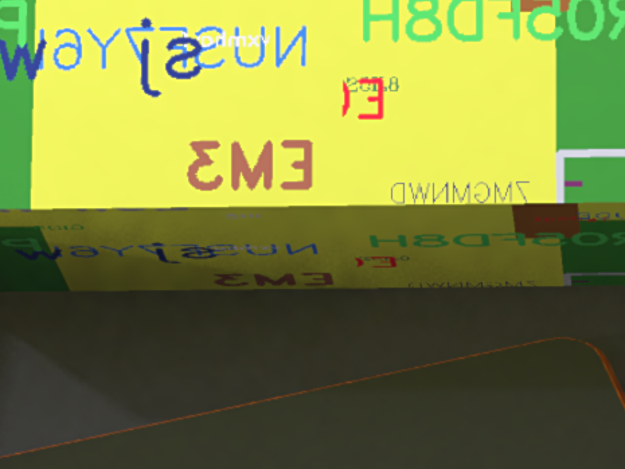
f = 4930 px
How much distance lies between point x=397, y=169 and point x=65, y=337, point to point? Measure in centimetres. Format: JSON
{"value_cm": 10.2}
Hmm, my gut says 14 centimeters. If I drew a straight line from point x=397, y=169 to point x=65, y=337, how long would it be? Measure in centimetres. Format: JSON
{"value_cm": 10.2}
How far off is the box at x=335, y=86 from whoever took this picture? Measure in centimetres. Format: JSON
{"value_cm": 106.1}
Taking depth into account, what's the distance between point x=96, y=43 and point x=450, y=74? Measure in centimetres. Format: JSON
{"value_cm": 7.7}
